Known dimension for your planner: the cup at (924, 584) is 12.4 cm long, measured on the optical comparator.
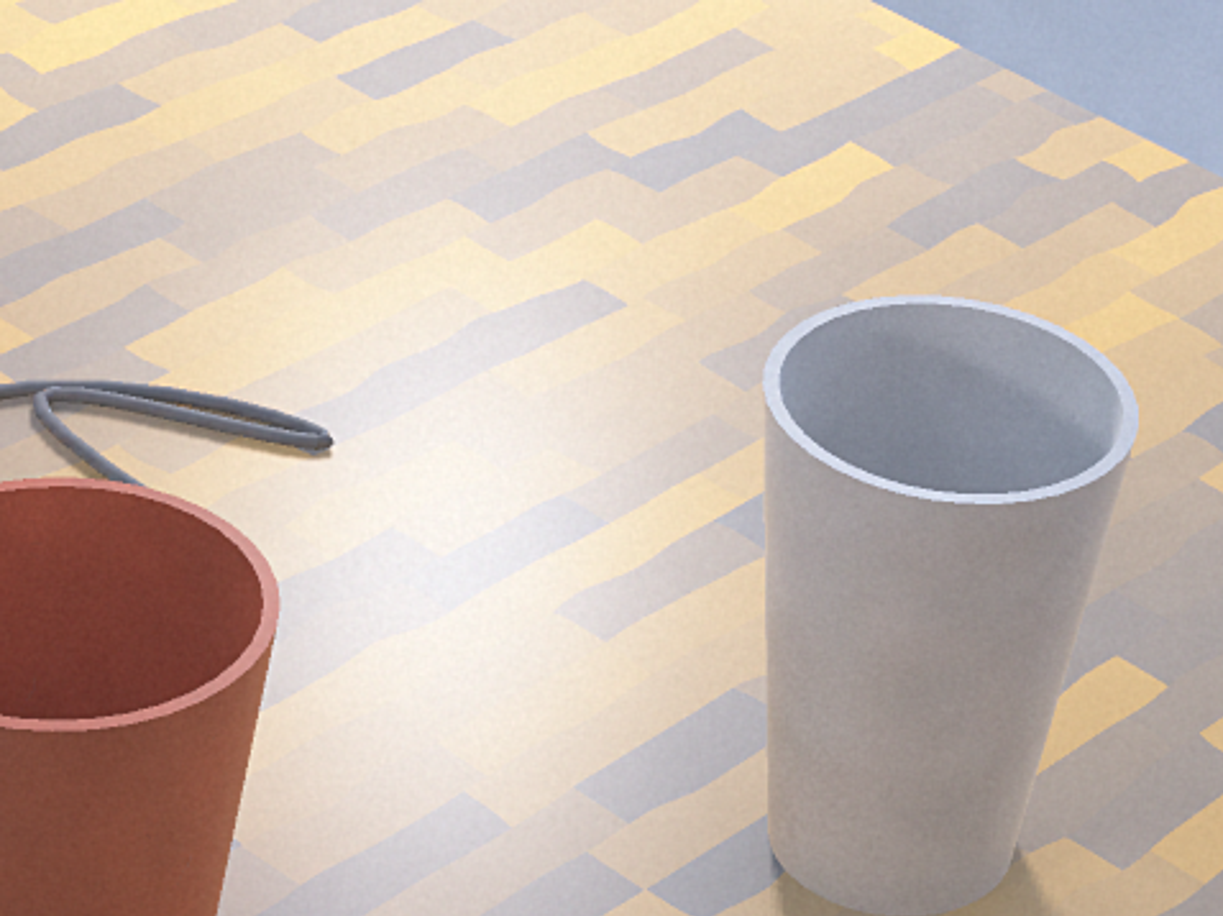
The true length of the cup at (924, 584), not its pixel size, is 12.4 cm.
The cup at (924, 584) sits 80.6 cm from the camera.
